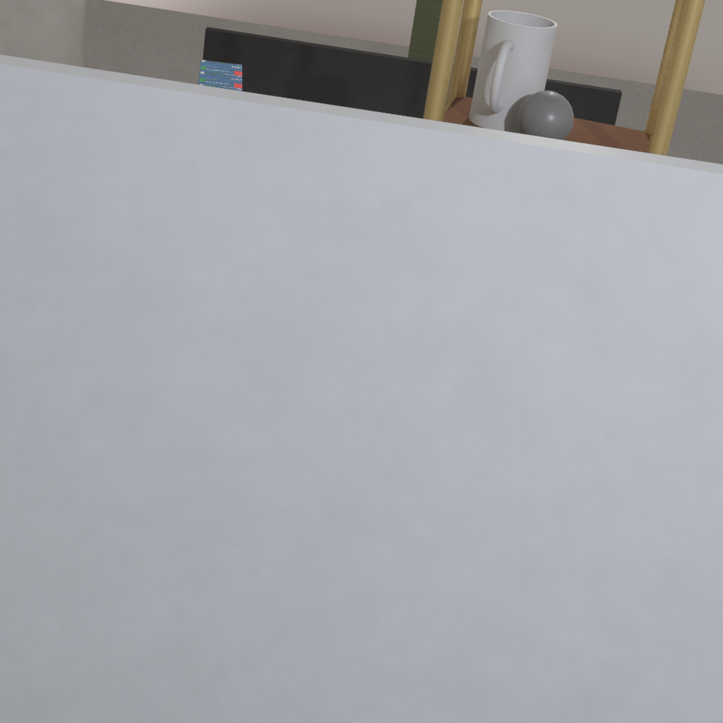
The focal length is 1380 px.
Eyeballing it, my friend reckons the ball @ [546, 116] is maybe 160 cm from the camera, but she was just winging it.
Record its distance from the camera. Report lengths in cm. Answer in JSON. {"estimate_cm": 138}
